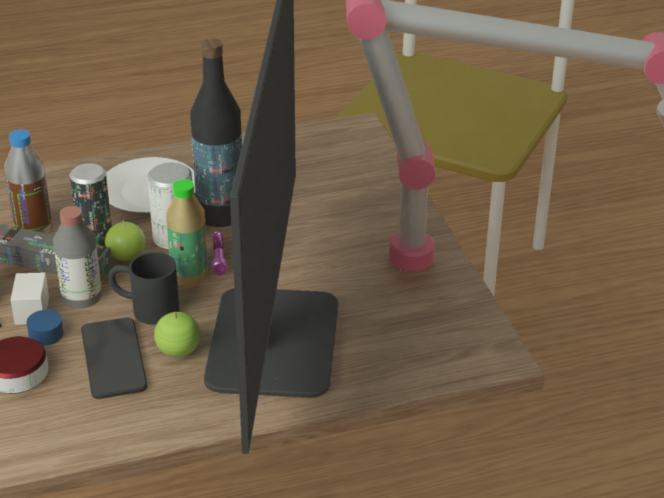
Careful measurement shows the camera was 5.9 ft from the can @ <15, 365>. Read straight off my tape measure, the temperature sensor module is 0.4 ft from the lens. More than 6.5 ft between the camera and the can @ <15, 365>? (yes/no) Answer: No.
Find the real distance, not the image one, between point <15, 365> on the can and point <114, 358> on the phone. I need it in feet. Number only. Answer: 0.4
